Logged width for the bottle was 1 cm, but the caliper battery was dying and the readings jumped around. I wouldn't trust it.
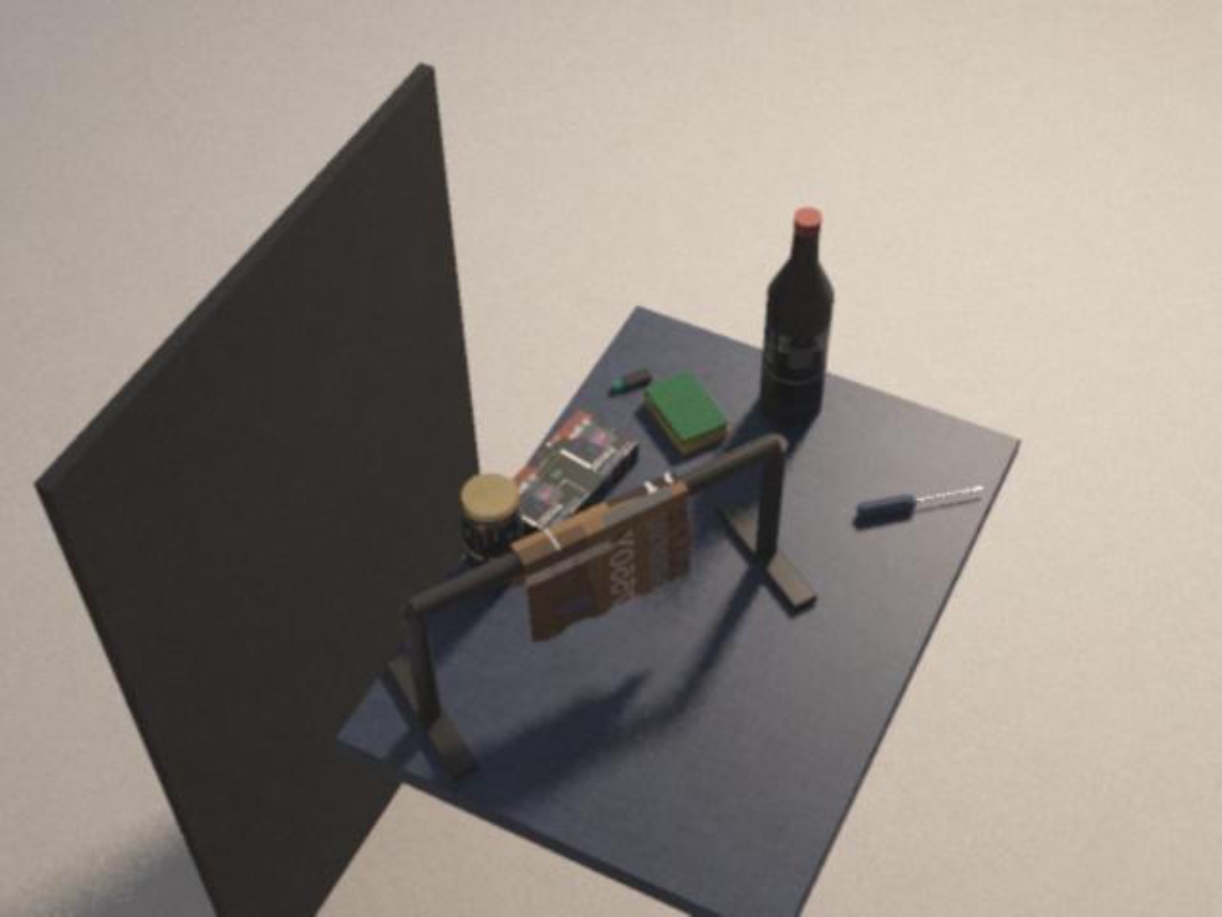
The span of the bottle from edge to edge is 7 cm.
